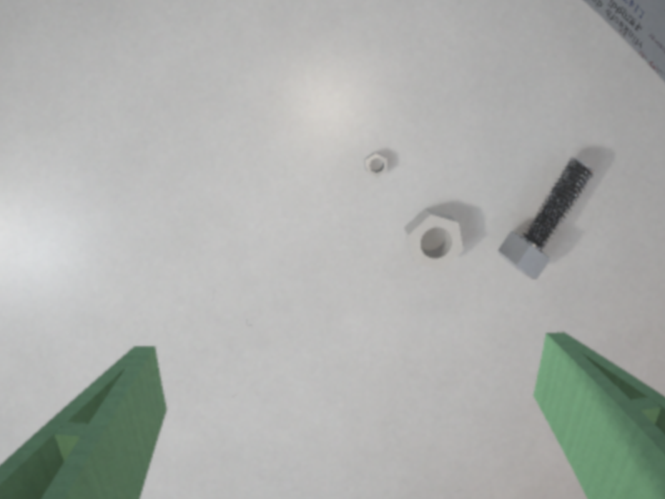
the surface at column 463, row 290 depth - 13.5 in
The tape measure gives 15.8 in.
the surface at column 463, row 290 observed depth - 15.8 in
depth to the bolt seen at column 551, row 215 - 14.1 in
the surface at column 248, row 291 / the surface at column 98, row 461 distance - 12.8 in
